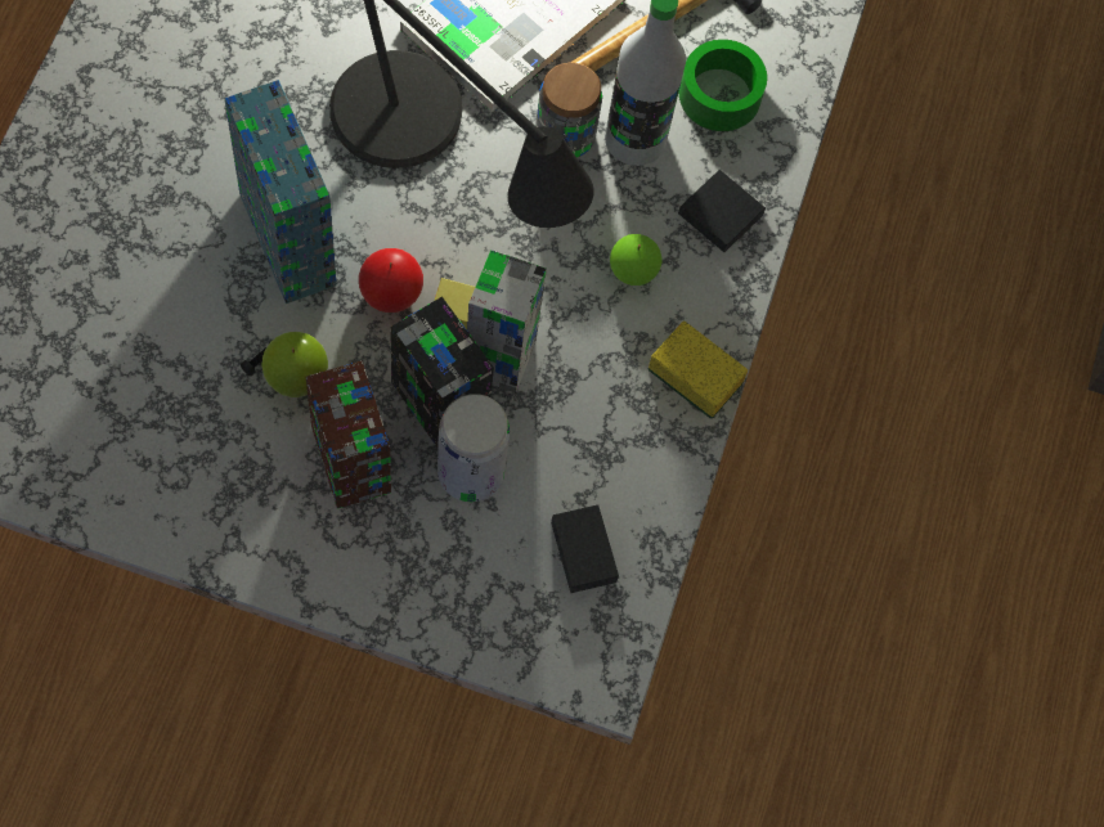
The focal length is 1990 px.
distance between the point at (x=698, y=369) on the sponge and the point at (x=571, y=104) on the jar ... 34 centimetres
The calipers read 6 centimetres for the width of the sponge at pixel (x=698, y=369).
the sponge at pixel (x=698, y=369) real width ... 6 centimetres
